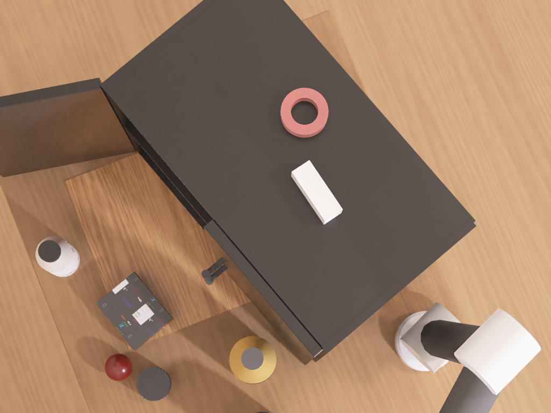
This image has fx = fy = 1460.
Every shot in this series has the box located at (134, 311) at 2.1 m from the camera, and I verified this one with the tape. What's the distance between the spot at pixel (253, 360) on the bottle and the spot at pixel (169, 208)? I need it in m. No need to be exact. Approx. 0.3 m.
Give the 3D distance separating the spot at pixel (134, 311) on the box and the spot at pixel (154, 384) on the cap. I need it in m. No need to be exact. Approx. 0.1 m.
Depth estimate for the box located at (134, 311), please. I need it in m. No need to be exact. 2.1 m.
